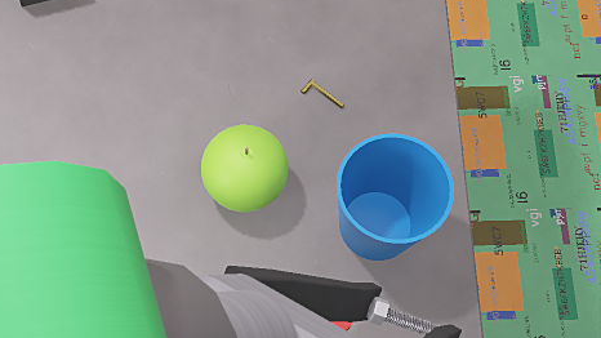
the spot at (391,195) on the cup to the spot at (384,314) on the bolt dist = 33 cm.
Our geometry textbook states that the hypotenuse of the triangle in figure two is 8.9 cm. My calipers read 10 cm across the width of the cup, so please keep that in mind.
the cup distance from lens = 96 cm.
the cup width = 10 cm.
